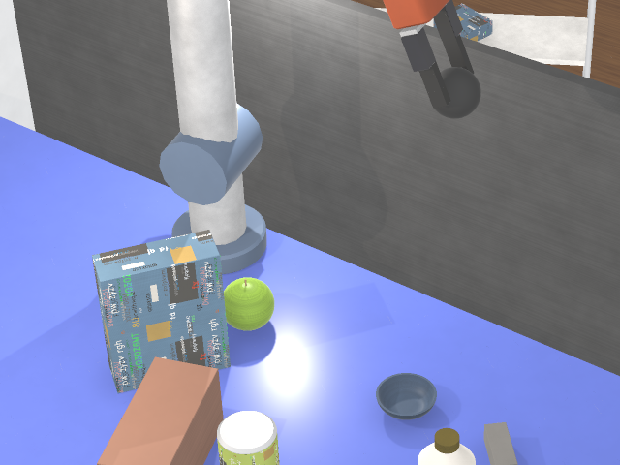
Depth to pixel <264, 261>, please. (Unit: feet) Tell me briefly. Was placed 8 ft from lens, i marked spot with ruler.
8 ft, as you mentioned.
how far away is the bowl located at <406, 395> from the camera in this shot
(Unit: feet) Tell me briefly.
The depth is 7 ft.
